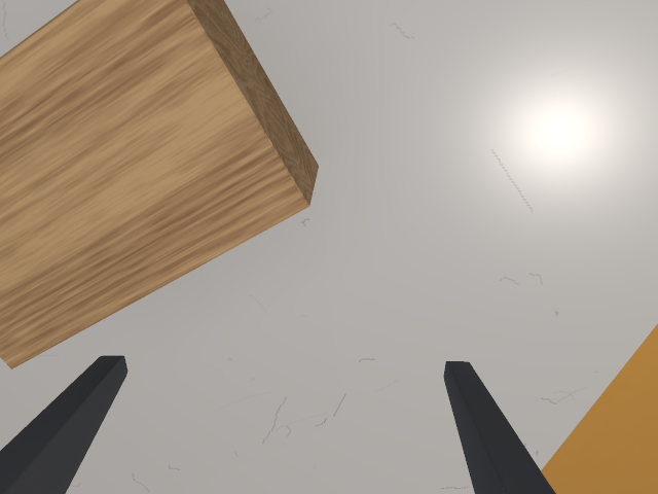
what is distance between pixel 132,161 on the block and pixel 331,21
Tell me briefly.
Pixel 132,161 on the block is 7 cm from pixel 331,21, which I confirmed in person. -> 7 cm
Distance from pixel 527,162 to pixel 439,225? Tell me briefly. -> Straight line: 3 cm.
